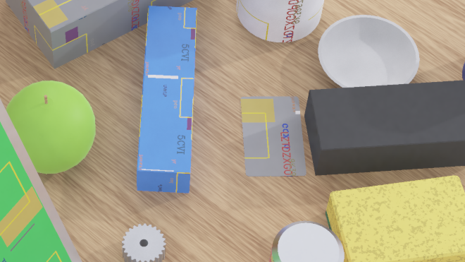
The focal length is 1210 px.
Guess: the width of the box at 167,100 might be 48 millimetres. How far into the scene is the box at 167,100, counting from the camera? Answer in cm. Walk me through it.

Actual span ~ 4.5 cm
Opposite edges: (142, 97), (192, 100)
Apparent span = sqrt((192 - 142)**2 + (100 - 97)**2) = 50 px
Distance = focal length * actual span / apparent span = 1210 * 4.5 / 50 = 108.9 cm
